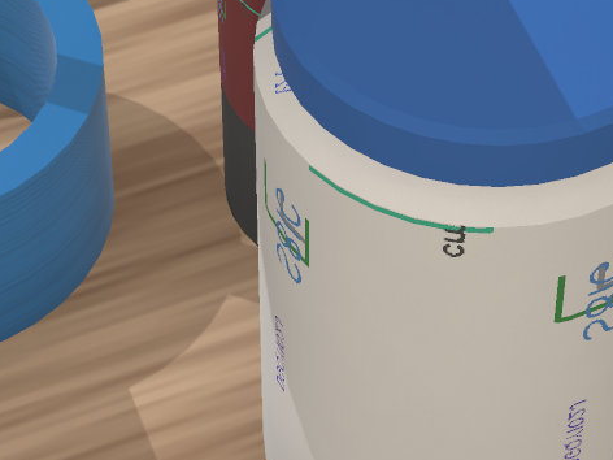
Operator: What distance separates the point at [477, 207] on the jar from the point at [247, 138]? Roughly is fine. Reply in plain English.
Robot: The straight-line distance between the point at [477, 207] on the jar and the point at [247, 138] is 6 inches.
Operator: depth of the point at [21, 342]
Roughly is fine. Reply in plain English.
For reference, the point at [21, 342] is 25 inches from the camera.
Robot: The point at [21, 342] is at a depth of 25 inches.
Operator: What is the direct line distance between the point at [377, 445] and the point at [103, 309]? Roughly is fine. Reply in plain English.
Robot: The Euclidean distance from the point at [377, 445] to the point at [103, 309] measures 4 inches.
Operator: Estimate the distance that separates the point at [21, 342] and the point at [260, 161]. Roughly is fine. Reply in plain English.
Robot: A string stretched from the point at [21, 342] to the point at [260, 161] would measure 5 inches.
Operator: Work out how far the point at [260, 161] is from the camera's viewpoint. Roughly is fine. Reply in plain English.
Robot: Measured from the camera, the point at [260, 161] is 21 inches away.
